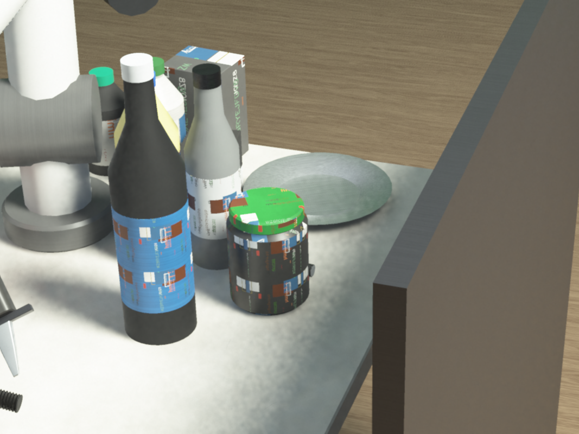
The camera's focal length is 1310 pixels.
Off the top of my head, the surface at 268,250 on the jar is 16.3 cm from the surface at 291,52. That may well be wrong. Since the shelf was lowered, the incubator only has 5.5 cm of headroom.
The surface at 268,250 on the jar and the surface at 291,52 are 226.7 cm apart.
